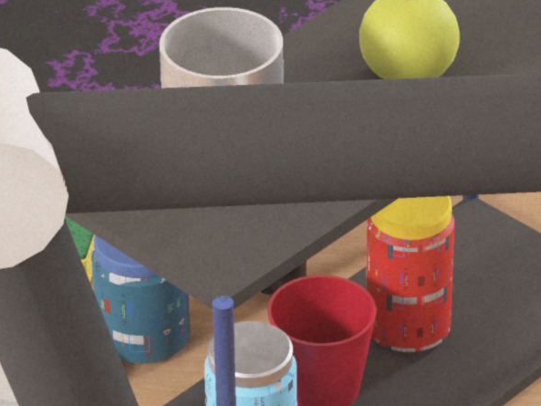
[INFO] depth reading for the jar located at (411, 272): 2.22 m
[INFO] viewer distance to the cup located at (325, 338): 2.26 m
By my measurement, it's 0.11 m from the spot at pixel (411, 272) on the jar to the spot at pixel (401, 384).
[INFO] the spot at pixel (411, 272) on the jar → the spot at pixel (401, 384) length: 0.11 m
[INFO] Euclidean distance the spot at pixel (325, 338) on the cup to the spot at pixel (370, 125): 0.76 m
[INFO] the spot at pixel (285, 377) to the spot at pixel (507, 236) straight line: 0.42 m
